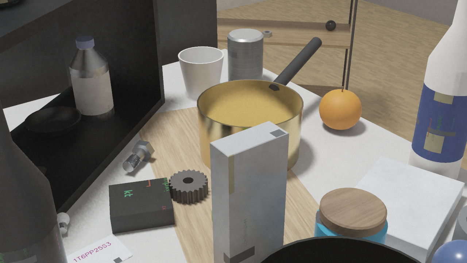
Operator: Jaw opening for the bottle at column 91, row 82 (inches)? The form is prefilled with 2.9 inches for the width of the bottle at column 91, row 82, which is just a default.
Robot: 2.5
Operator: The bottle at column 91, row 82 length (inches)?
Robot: 6.1
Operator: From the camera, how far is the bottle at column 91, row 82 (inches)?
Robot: 35.4
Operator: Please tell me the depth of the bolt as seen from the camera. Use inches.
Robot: 32.7
